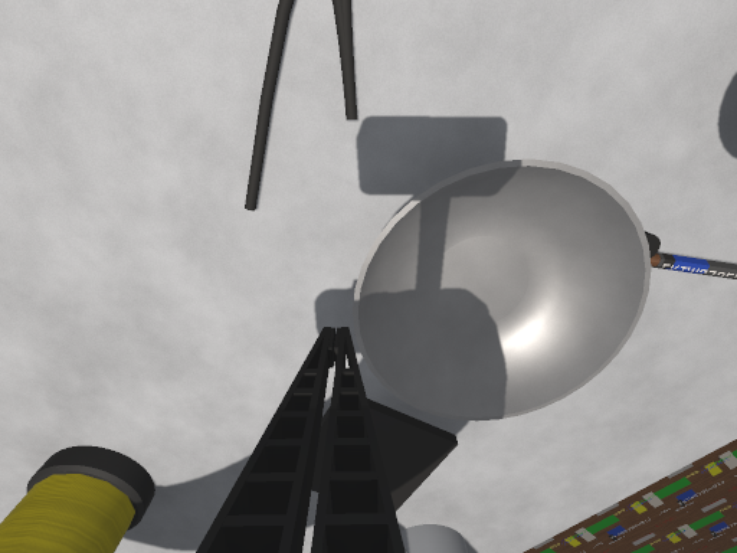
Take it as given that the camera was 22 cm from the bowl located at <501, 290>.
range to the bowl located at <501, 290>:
22 cm
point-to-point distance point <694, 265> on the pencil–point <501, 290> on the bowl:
11.5 cm
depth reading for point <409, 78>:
17.4 cm
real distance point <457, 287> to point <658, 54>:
15.4 cm
